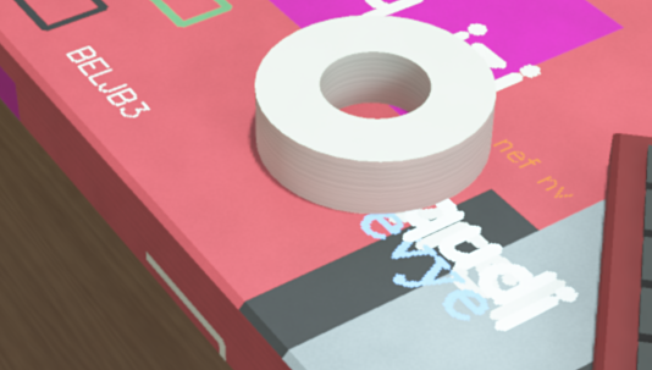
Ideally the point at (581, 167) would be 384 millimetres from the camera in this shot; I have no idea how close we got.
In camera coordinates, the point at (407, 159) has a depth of 453 millimetres.
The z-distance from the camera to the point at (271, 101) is 471 millimetres.
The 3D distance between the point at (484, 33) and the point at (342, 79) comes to 61 millimetres.
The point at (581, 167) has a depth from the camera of 481 millimetres.
